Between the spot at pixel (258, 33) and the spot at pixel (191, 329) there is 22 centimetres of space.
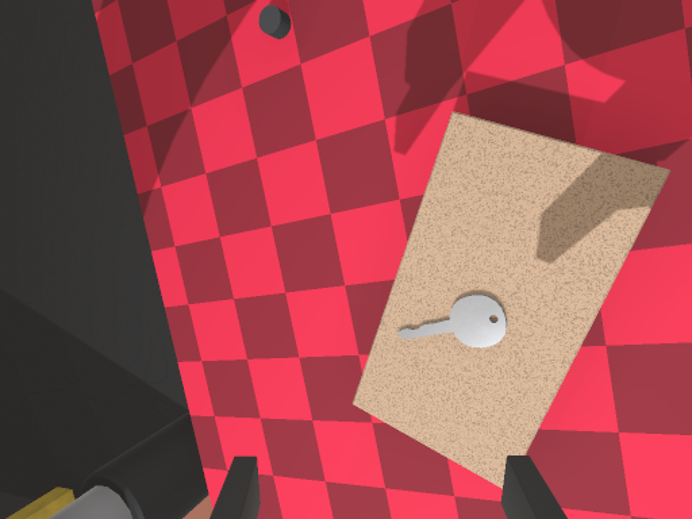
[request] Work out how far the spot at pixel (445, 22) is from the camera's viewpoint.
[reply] 22.7 centimetres
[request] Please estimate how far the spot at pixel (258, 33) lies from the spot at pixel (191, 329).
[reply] 22 centimetres
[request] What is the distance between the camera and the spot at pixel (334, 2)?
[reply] 25.1 centimetres
